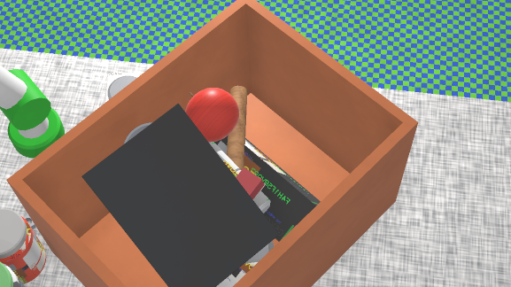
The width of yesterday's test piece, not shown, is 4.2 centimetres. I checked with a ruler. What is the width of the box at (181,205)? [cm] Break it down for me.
Distance ~ 85.8 cm
Edge pixels: (134, 243), (228, 170)
Span in pixels = sqrt((228 - 134)**2 + (243 - 170)**2) = 119 px
Focal length ~ 790 px
Physical span = distance * span in pixels / focal length = 85.8 * 119 / 790 = 12.9 cm
